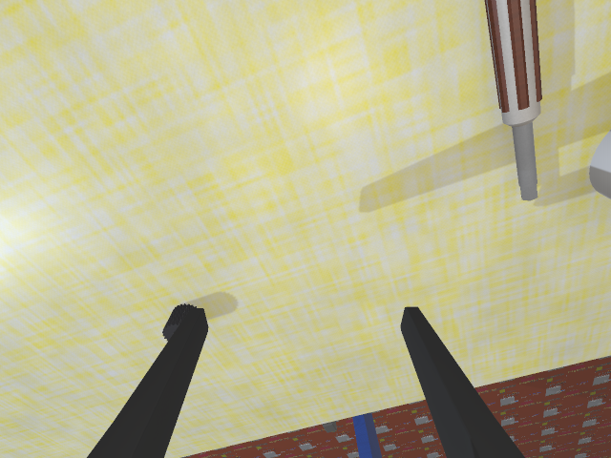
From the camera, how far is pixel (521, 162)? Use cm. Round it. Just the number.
15
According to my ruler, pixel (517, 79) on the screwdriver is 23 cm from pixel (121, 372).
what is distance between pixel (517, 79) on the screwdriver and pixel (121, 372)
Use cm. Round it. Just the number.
23
